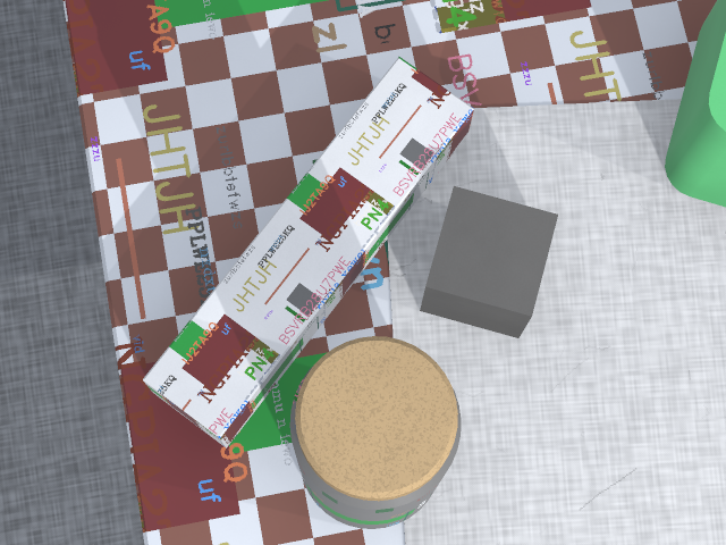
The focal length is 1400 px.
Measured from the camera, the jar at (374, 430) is 0.52 m away.
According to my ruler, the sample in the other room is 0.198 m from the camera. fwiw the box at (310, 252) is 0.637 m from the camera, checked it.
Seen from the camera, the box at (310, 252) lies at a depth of 0.637 m.
